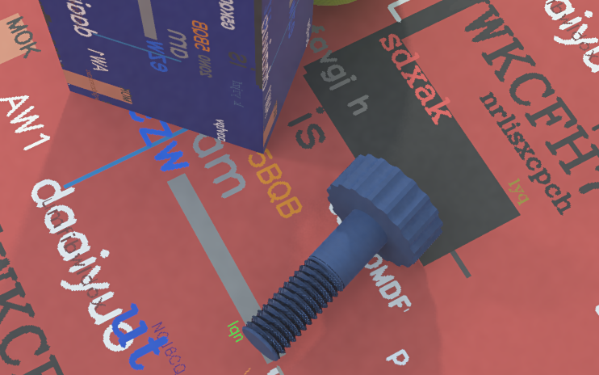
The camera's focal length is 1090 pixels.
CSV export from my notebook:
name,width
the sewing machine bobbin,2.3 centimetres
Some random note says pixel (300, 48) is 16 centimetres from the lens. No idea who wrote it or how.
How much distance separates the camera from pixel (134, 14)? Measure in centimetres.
Roughly 41.9 centimetres.
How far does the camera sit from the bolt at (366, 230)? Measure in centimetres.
Depth: 44.6 centimetres.
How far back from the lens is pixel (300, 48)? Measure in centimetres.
It's 50.3 centimetres away.
